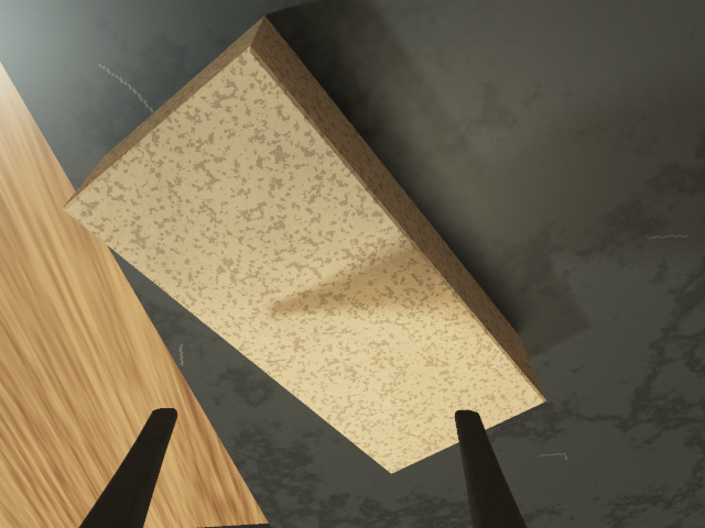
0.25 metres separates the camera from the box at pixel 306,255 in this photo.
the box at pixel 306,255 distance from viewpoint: 0.25 metres
